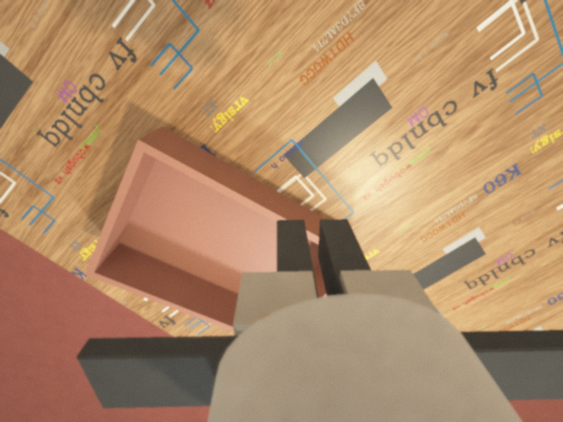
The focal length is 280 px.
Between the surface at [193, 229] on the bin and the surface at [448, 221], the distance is 31.1 cm.
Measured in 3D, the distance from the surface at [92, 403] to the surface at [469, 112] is 211.3 cm.
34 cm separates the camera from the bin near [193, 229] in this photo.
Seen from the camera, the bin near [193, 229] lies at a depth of 34 cm.
